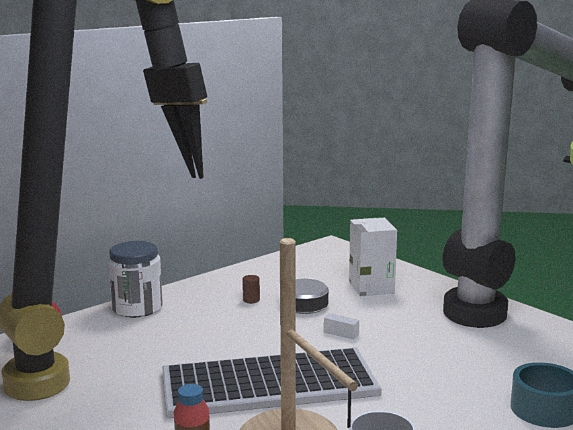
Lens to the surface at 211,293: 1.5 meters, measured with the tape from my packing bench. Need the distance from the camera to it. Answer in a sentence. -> In camera coordinates, the surface at 211,293 has a depth of 1.5 meters.
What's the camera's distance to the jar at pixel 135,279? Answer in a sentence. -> Along the camera's viewing axis, the jar at pixel 135,279 is 1.377 meters out.
